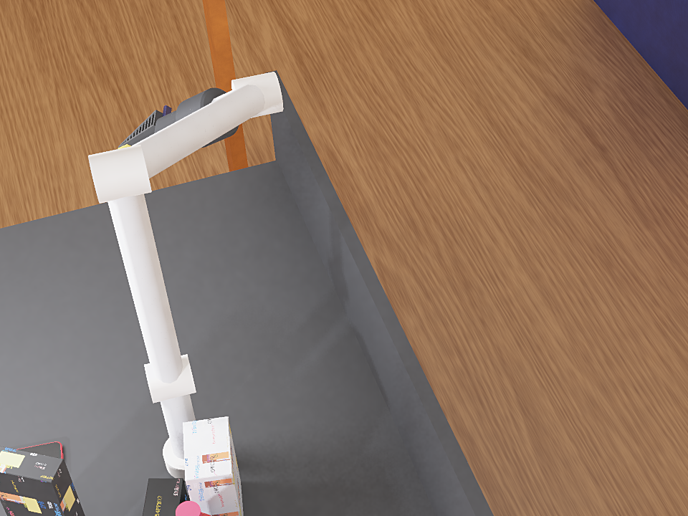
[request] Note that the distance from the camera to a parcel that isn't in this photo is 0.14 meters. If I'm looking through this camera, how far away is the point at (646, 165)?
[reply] About 2.98 meters.
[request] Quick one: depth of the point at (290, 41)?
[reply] About 3.43 meters.
